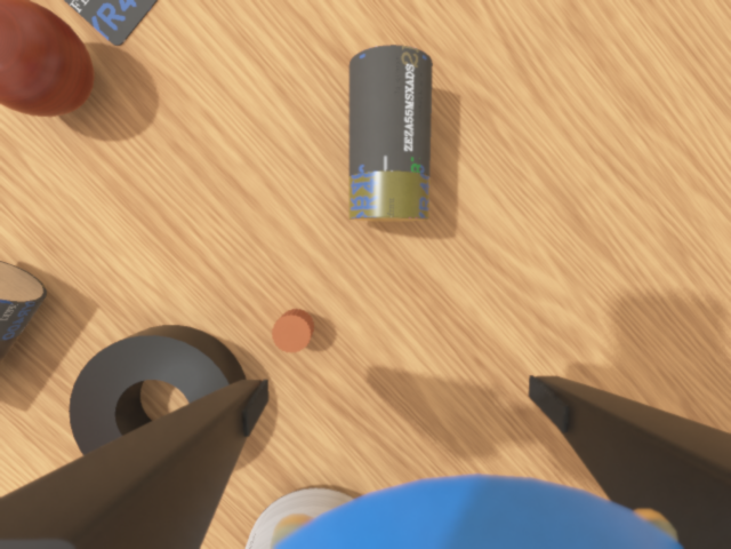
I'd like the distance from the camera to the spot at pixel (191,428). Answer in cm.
7.7

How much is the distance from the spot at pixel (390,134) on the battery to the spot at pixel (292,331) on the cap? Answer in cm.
8.9

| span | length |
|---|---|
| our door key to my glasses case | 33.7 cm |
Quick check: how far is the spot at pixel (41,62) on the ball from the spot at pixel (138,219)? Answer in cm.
6.3

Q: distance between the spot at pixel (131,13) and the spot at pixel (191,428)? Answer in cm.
17.6

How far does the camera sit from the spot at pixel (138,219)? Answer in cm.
16.9

